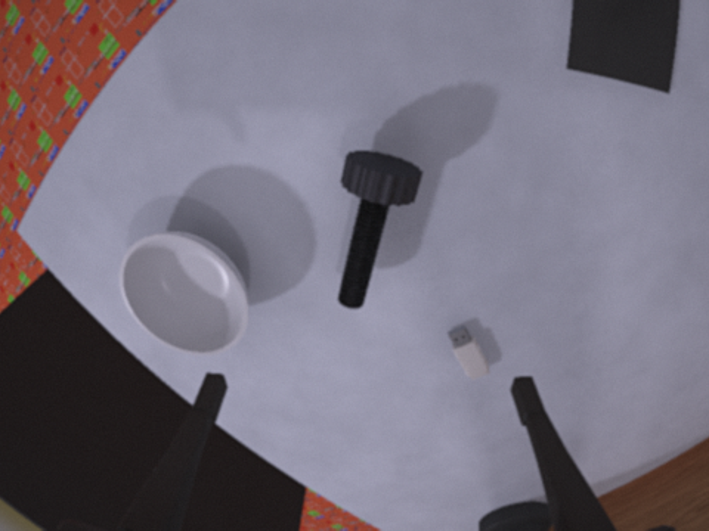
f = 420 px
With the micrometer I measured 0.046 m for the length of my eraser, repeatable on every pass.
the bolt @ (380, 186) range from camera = 0.185 m
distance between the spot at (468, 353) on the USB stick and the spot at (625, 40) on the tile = 0.216 m
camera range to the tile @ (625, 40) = 0.164 m
